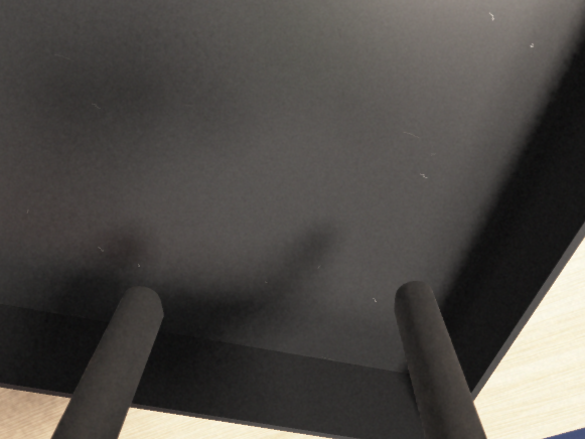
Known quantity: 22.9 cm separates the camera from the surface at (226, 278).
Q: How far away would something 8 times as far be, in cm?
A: 183.2 cm
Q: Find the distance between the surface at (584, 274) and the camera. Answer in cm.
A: 22.3 cm
